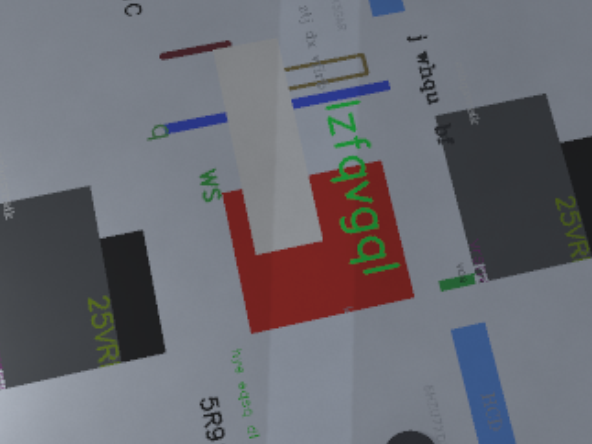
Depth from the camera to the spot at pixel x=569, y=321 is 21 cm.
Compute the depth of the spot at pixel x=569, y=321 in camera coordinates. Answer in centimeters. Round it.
21 cm.
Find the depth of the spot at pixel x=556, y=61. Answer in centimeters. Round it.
23 cm.
